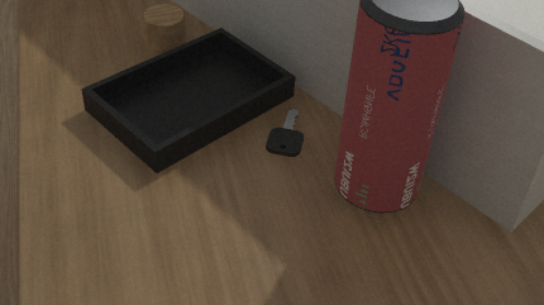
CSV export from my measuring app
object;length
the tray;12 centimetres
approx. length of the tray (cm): 12
